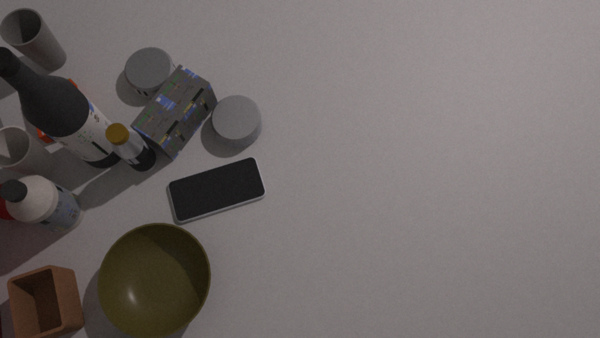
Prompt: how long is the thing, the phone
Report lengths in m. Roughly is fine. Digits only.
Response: 0.15

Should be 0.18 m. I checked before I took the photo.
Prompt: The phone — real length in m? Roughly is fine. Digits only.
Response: 0.18

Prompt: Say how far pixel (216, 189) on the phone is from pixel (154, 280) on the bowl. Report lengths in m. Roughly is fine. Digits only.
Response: 0.2

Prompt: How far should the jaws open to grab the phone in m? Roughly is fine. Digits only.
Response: 0.09

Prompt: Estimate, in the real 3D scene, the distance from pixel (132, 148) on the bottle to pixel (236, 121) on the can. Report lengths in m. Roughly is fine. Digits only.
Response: 0.21

